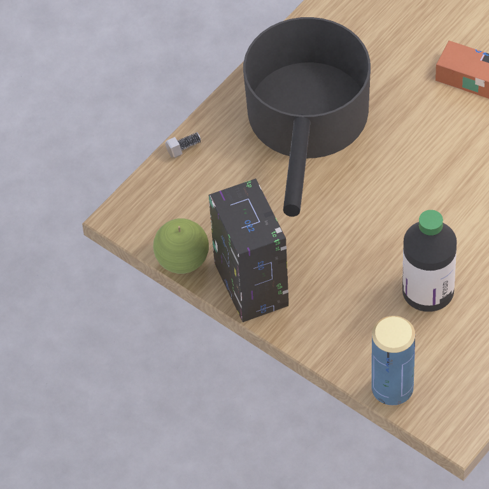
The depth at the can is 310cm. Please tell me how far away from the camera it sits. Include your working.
Distance = 310.0 cm (as stated)
So the depth is 310.0 cm.
